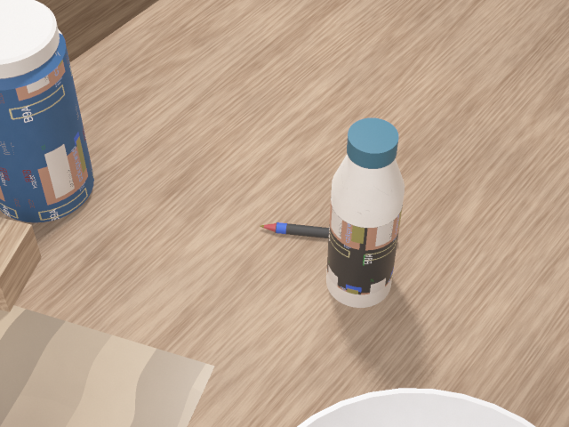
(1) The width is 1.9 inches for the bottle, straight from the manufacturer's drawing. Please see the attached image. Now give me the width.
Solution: 1.9 inches
